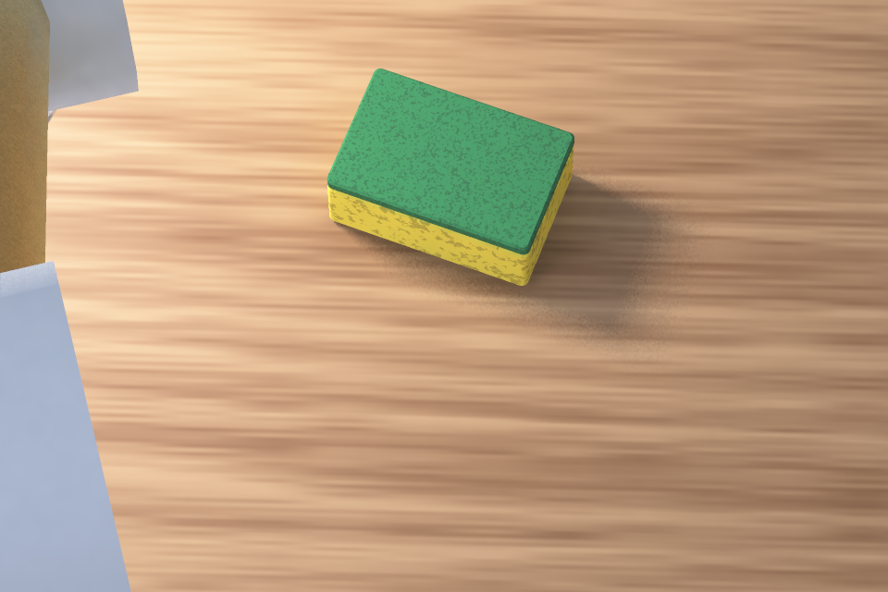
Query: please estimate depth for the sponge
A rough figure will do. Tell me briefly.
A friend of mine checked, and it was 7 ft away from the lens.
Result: 7 ft.
